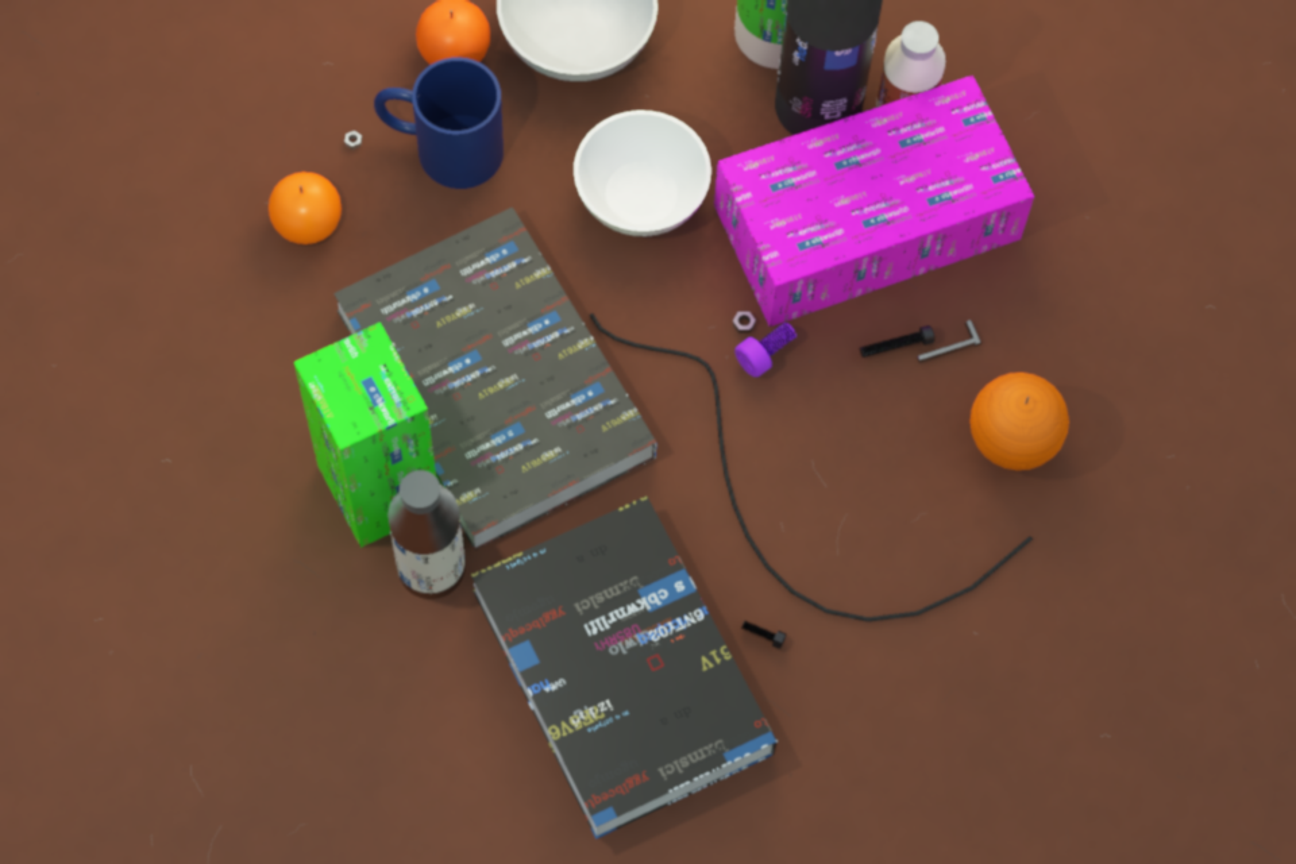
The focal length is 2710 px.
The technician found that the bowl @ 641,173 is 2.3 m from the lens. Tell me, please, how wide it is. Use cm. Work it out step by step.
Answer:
Depth = 230.0 cm (from the question)
Opposite edges: (597, 126), (688, 217)
Apparent size = sqrt((688 - 597)**2 + (217 - 126)**2) = 129 px
Real size = depth * apparent size / focal length = 230.0 * 129 / 2710 = 10.9 cm
